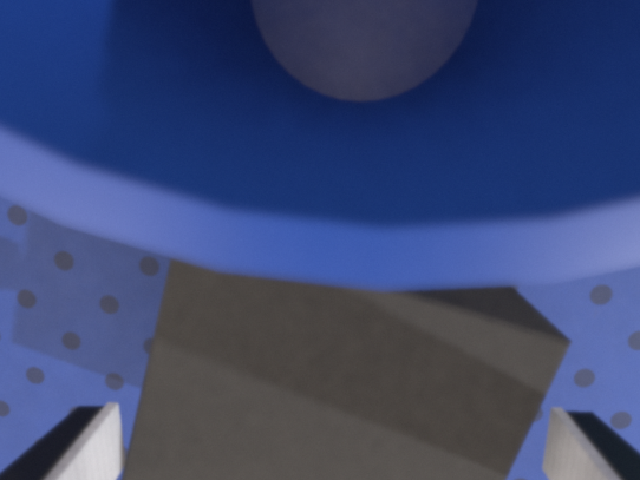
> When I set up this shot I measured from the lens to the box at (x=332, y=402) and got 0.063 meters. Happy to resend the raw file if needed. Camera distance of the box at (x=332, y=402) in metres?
0.063 meters
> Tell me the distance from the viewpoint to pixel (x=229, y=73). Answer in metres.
0.051 meters
